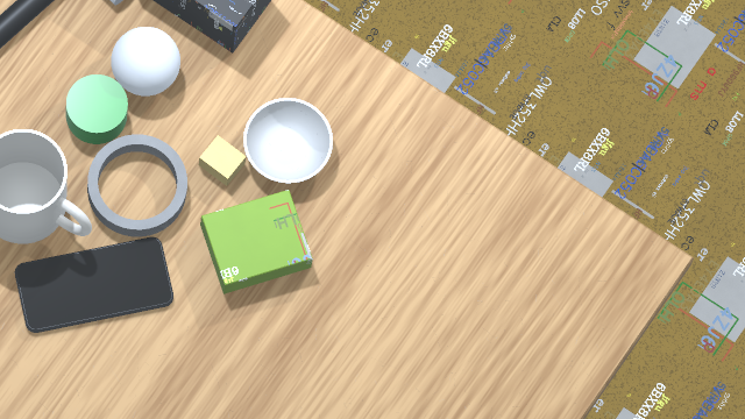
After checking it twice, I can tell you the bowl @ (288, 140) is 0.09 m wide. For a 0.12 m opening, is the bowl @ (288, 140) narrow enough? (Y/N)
Y.
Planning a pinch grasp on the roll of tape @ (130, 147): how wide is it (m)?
0.1 m wide.
